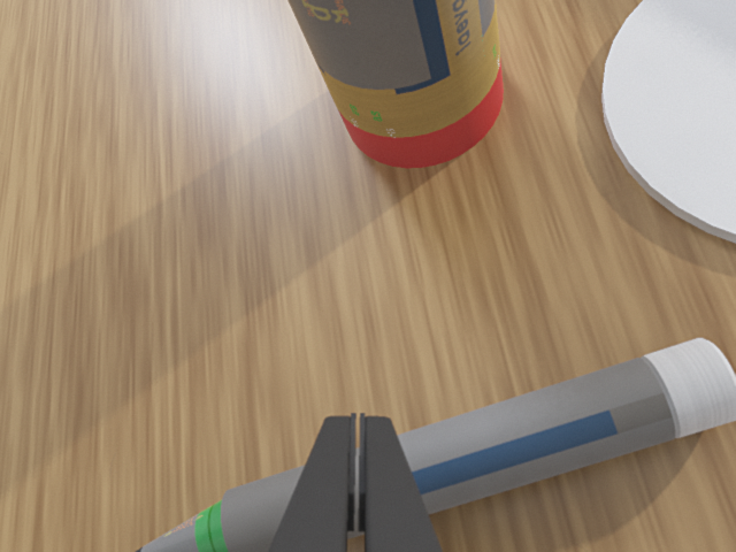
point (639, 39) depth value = 17.9cm
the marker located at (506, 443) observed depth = 13.1cm
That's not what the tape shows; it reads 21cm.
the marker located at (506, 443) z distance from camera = 21cm
